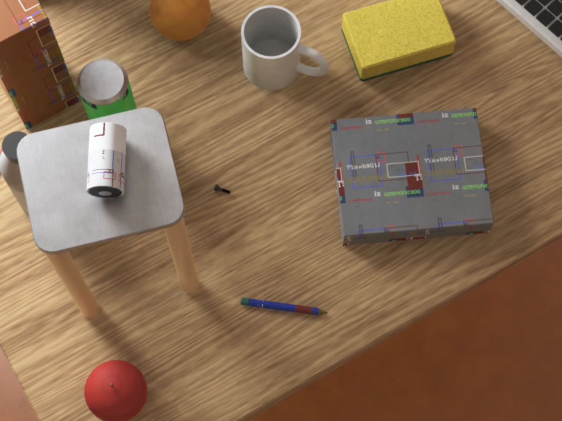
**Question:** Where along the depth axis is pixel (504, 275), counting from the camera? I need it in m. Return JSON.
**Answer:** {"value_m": 2.316}

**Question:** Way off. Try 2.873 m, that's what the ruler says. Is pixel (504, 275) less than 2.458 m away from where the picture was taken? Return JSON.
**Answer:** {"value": false}

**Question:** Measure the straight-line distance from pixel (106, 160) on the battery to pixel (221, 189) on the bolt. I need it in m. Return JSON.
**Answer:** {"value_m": 0.365}

